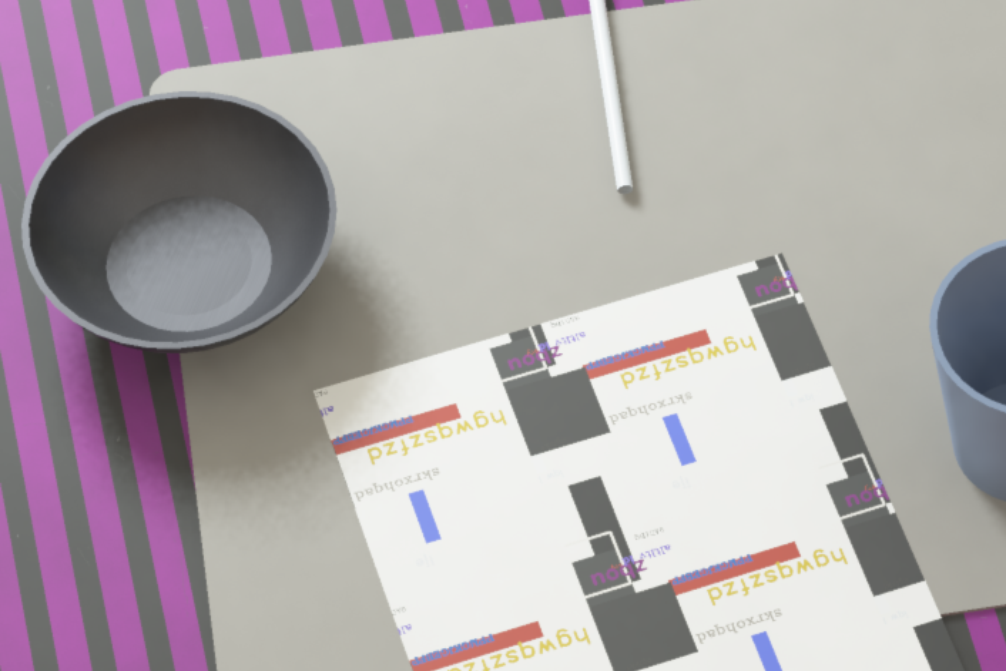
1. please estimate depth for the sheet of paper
approximately 1.66 m
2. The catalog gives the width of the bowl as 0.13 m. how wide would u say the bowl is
0.13 m
